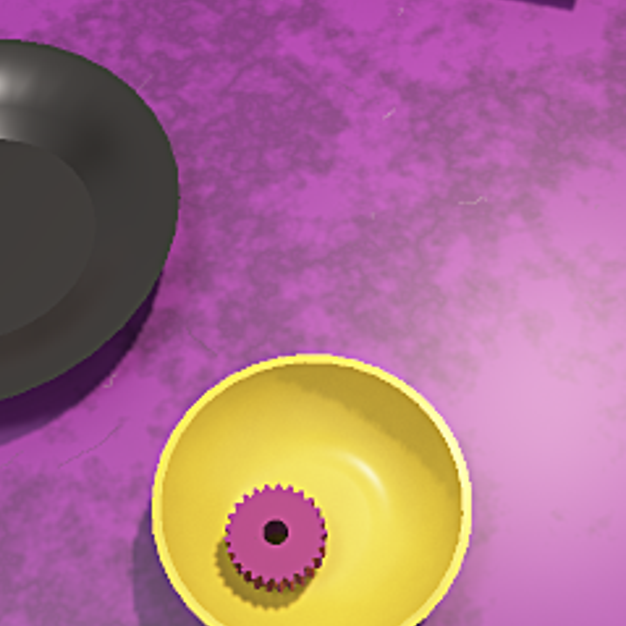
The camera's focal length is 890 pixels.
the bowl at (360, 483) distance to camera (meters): 0.329
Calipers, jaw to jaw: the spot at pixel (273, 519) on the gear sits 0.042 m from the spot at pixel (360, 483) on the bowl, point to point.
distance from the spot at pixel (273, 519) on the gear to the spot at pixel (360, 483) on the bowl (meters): 0.042
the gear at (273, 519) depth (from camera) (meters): 0.302
